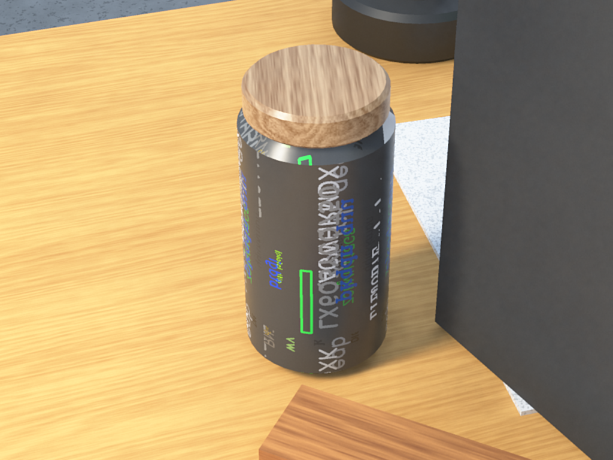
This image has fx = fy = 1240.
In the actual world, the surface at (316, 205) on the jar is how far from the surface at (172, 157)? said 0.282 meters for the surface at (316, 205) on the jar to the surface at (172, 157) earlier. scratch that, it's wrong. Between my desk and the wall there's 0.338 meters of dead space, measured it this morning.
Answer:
Approx. 0.226 meters
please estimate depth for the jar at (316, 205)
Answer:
Approx. 0.509 meters
